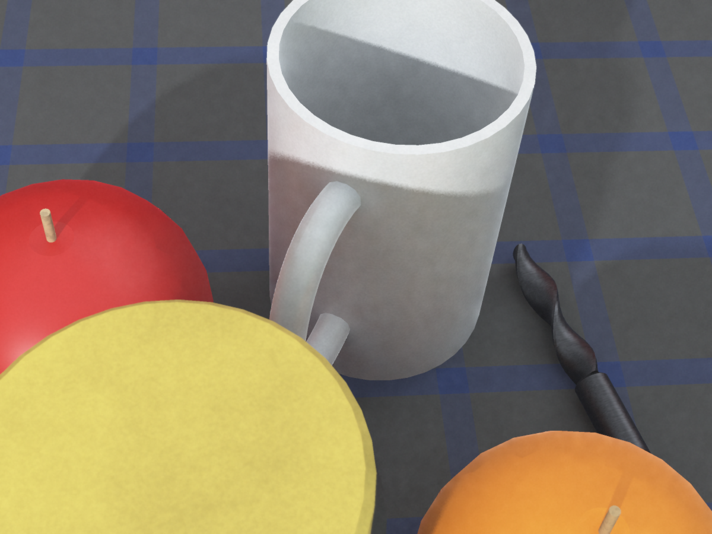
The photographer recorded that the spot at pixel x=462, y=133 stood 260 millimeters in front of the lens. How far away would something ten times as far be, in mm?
2600 millimeters
